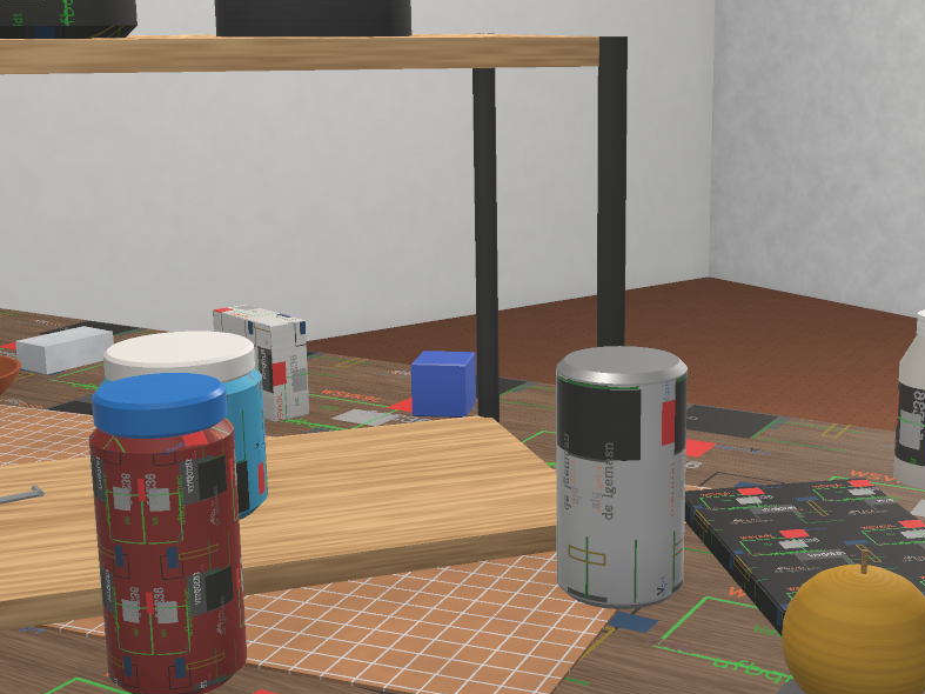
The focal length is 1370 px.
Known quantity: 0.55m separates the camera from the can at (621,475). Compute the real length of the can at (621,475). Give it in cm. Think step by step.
Depth ≈ 55.0 cm, as given
Endpoints: (621, 346), (621, 608)
Apparent size = 608 - 346 = 262 px
Physical size = depth × apparent size / focal length = 55.0 × 262 / 1370 = 10.5 cm
